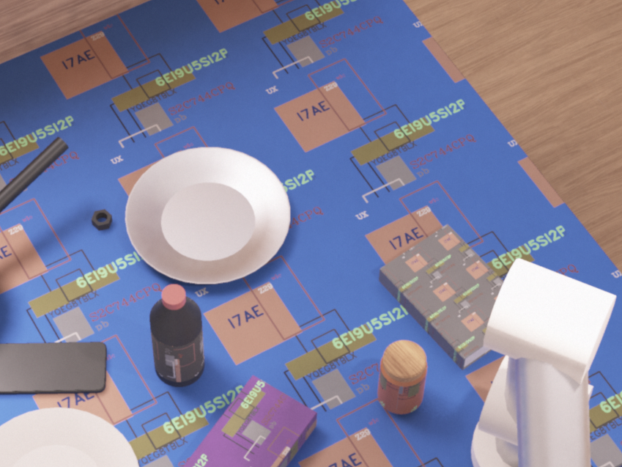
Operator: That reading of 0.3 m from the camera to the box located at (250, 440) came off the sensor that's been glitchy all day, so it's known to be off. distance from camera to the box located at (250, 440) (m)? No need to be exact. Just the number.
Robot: 2.3
